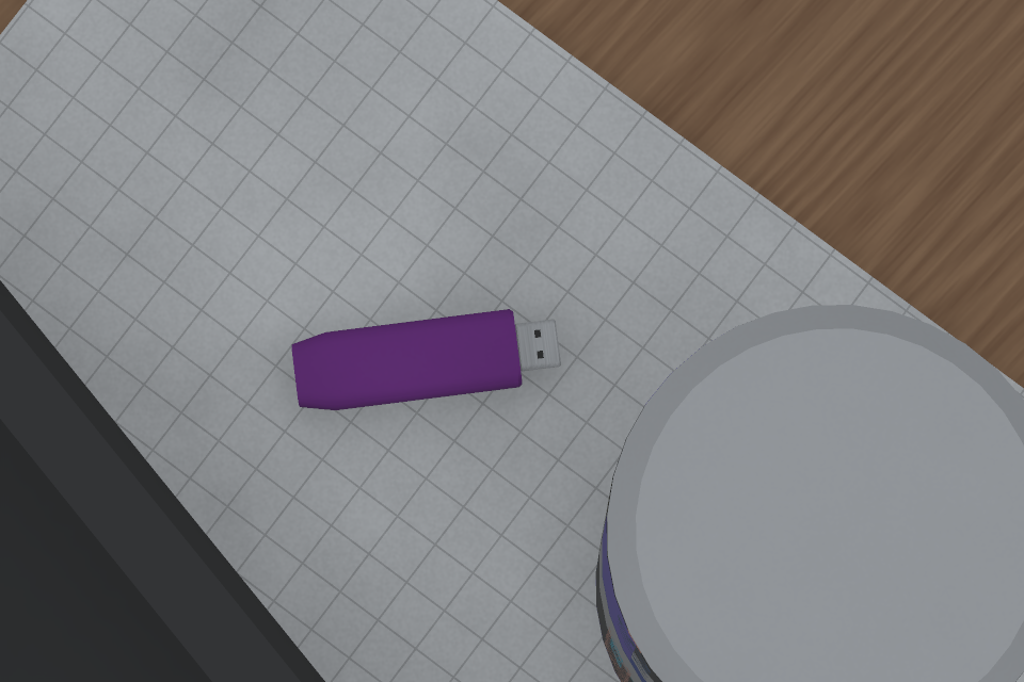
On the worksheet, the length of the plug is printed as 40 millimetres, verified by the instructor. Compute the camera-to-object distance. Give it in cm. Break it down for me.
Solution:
Physical span = 4.0 cm (your figure)
Opposite edges: (294, 375), (557, 342)
Span in the image = √((557 - 294)² + (375 - 342)²) = 265 px
Focal length ≈ 4170 px
Distance from the camera = focal length · physical span / span in the image = 4170 · 4.0 / 265 = 62.9 cm
